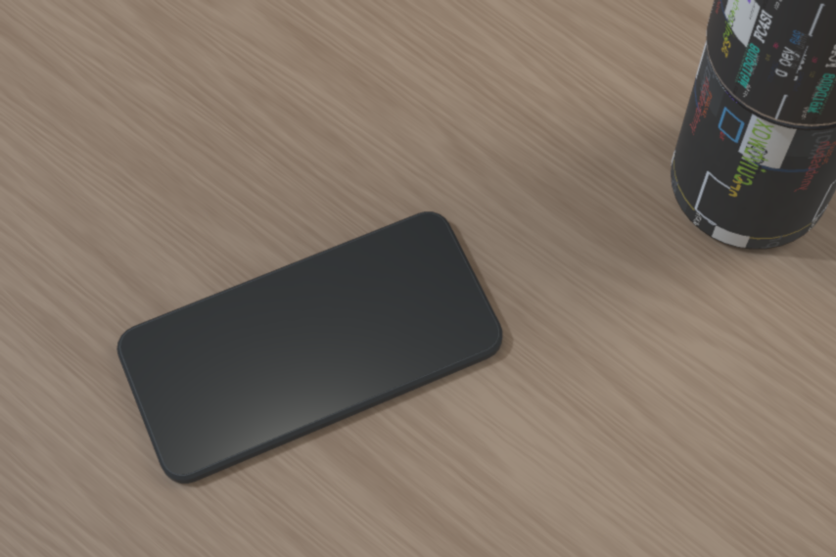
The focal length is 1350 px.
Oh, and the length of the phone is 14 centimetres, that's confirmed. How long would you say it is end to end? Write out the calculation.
True size = 14.0 cm (given)
So the length is 14.0 cm.
